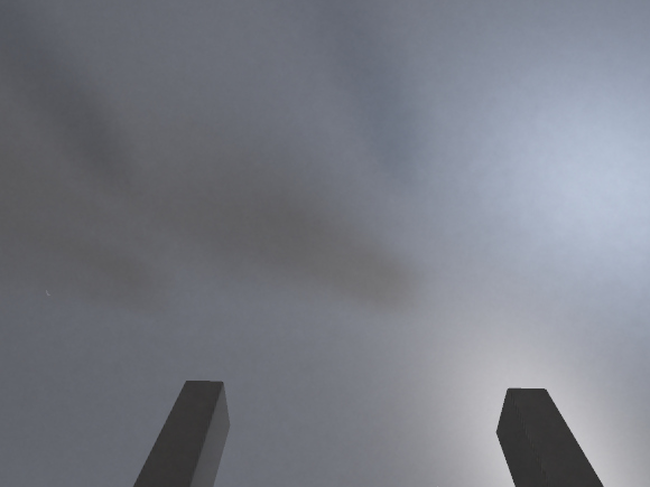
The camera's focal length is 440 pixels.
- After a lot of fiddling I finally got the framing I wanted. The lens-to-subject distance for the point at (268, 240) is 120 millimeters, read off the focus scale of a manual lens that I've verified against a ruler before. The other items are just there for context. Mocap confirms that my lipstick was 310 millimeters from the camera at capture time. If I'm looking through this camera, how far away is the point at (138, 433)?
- Roughly 160 millimeters
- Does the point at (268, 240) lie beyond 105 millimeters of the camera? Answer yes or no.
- Yes
